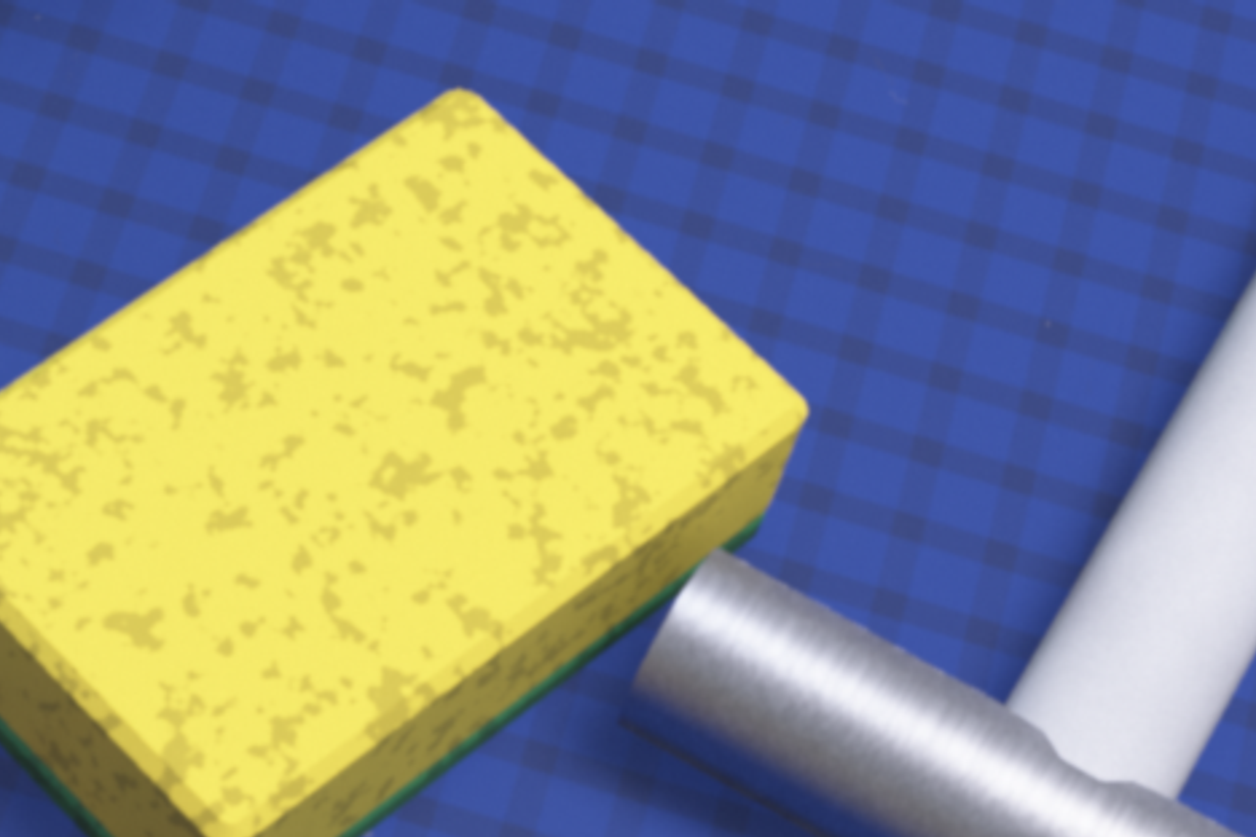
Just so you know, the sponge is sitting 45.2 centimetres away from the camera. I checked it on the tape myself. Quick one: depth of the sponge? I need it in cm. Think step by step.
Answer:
Depth = 45.2 cm (as stated)
There's nothing to calculate: the depth is 45.2 cm.
